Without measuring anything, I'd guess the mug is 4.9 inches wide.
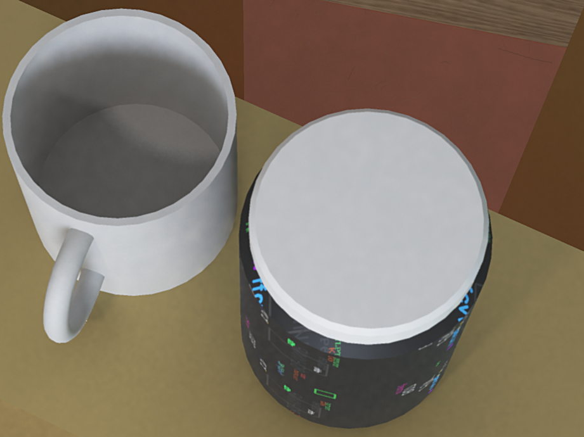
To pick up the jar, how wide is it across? 3.4 inches
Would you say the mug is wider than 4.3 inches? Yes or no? No
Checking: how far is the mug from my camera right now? 29.8 inches
